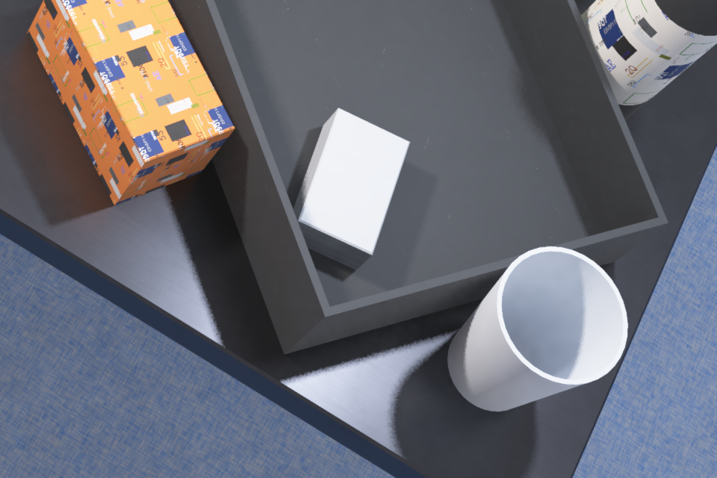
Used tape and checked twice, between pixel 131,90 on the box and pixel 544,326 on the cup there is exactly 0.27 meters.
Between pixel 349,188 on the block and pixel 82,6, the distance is 0.18 meters.
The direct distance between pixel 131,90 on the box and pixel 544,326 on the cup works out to 0.27 meters.
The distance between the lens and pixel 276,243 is 1.08 meters.
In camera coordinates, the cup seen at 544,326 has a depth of 1.14 meters.
